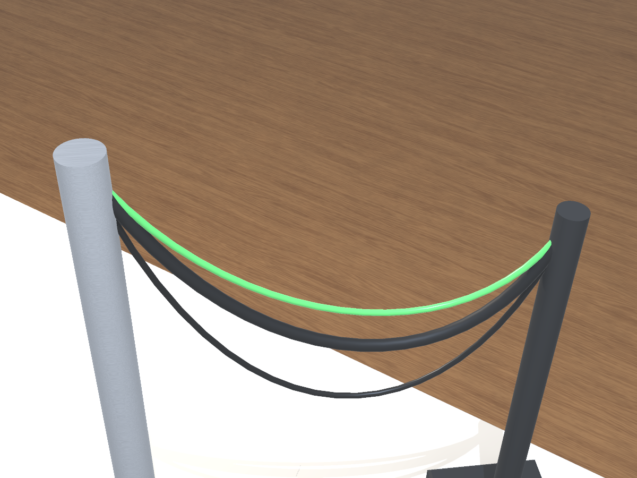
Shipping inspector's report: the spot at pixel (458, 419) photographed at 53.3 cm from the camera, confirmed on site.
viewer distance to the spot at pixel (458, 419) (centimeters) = 53.3
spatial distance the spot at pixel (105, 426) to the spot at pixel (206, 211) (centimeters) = 136.3
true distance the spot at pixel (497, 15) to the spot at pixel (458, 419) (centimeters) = 206.2
